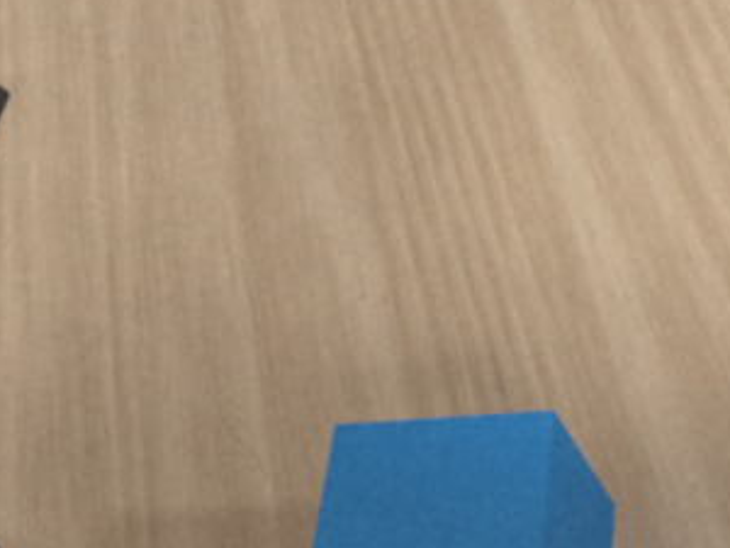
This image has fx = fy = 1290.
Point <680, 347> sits 231 millimeters from the camera.
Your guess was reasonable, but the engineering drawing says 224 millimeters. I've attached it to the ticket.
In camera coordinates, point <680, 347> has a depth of 224 millimeters.
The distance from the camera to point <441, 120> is 278 millimeters.
